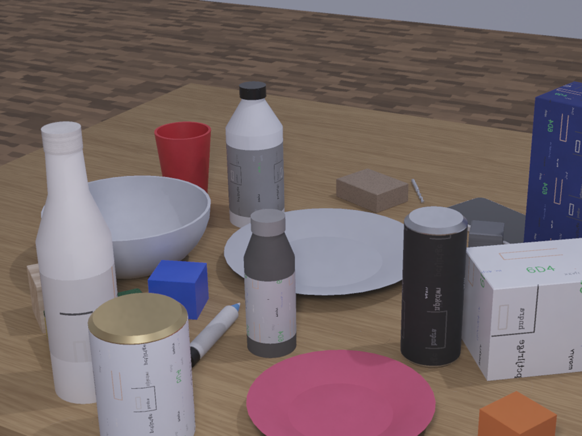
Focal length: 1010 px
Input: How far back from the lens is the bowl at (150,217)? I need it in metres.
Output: ~1.134 m.
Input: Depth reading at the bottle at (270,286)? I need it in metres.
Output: ~0.871 m.
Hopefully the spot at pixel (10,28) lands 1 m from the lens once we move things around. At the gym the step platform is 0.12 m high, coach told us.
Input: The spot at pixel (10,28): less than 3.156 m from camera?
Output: No.
